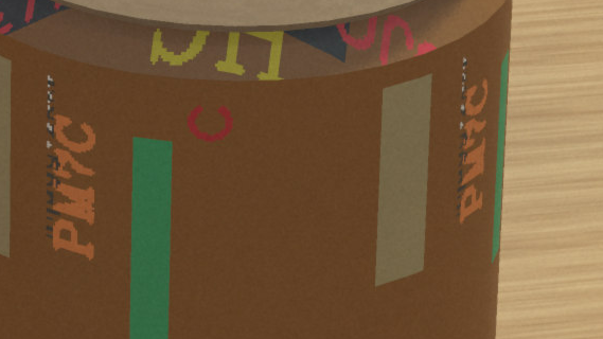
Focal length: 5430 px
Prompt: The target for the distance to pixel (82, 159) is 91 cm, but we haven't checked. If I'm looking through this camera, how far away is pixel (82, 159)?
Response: It's roughly 78.6 cm from the lens.

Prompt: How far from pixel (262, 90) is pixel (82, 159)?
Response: It comes to 2.9 cm.

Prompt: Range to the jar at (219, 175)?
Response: 78.2 cm, roughly.

